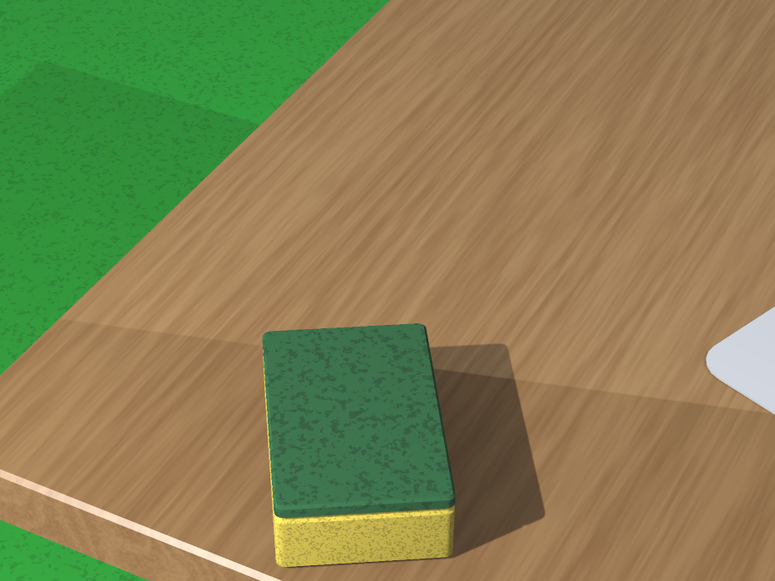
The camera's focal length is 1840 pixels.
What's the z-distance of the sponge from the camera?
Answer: Along the camera's viewing axis, the sponge is 670 millimetres out.
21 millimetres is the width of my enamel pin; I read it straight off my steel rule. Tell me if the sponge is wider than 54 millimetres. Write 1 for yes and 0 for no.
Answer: 1
